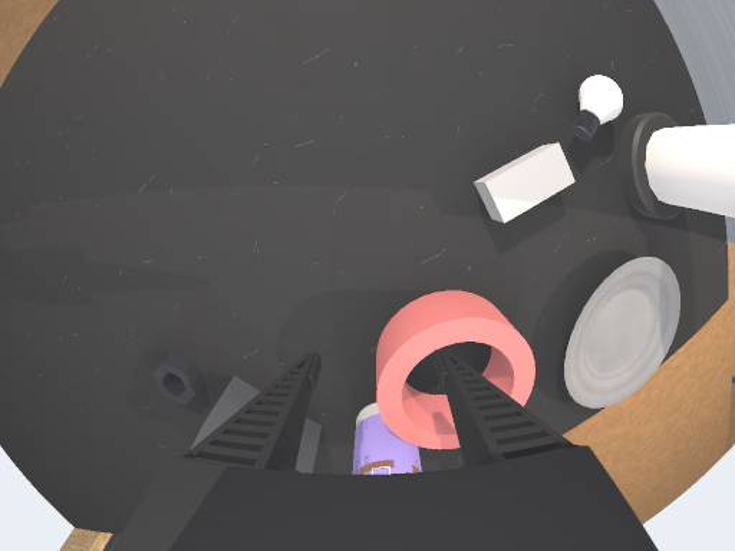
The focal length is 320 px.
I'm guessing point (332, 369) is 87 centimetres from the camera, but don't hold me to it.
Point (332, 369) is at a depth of 24 centimetres.
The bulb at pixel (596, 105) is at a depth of 16 centimetres.
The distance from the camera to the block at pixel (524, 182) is 18 centimetres.
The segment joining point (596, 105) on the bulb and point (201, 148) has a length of 28 centimetres.
